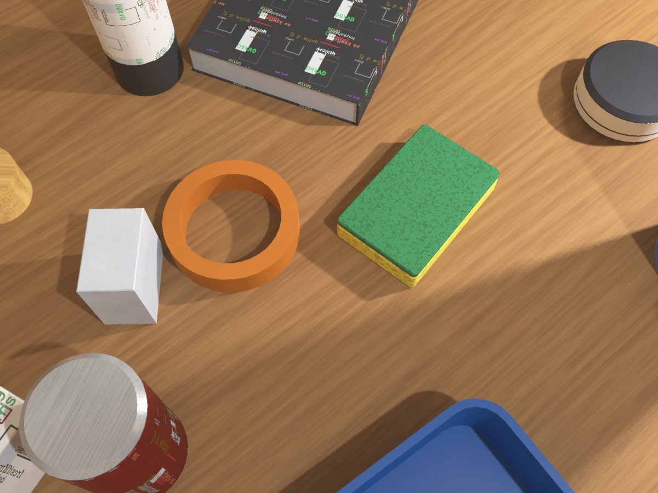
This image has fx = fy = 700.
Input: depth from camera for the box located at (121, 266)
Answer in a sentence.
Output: The camera sees the box located at (121, 266) at a depth of 459 mm.
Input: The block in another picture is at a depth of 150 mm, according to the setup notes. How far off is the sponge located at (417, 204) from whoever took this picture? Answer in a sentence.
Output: The camera sees the sponge located at (417, 204) at a depth of 523 mm.
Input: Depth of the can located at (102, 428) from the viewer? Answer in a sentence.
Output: The can located at (102, 428) is at a depth of 356 mm.
